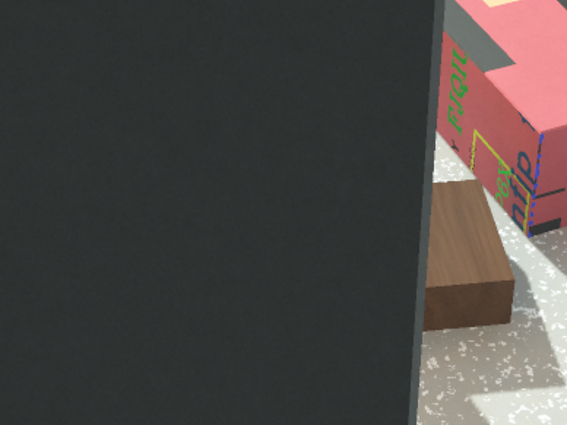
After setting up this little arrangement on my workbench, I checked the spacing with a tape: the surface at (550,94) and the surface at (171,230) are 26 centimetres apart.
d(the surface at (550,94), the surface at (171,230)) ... 26 centimetres
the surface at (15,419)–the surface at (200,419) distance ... 5.4 centimetres
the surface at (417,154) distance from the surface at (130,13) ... 6 centimetres
